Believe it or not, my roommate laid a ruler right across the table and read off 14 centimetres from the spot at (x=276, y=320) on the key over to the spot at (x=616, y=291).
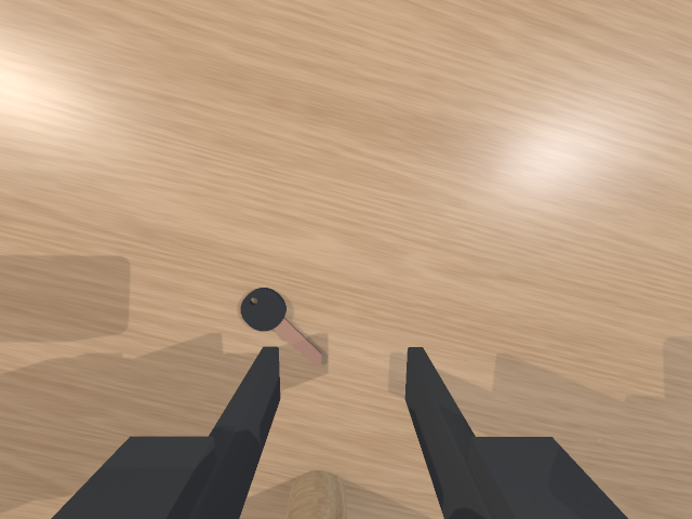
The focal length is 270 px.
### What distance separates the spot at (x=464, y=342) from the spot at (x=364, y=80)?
10.9 centimetres

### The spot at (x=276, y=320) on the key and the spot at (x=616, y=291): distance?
14 centimetres

